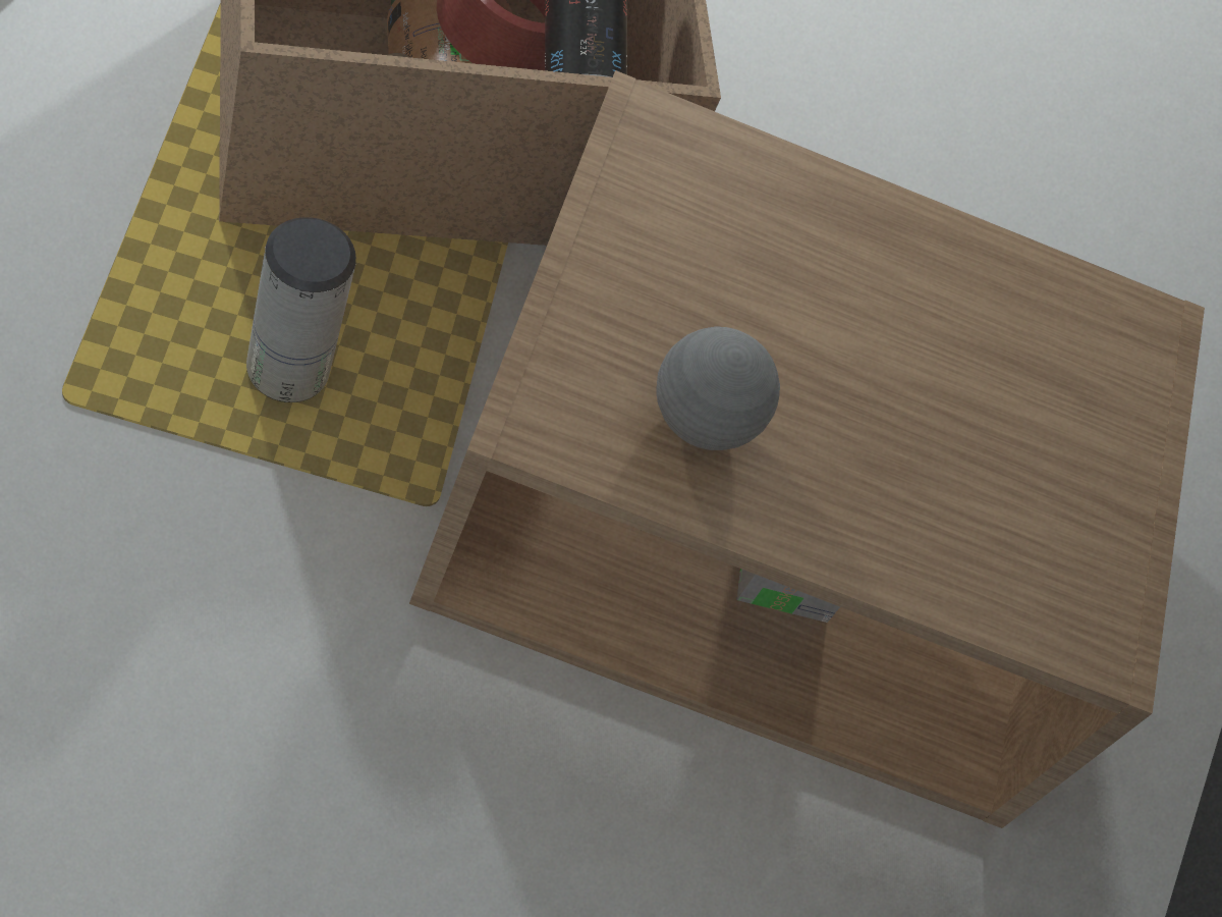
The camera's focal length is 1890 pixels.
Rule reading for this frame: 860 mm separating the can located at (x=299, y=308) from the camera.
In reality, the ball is 50 mm wide.
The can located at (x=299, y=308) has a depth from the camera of 860 mm.
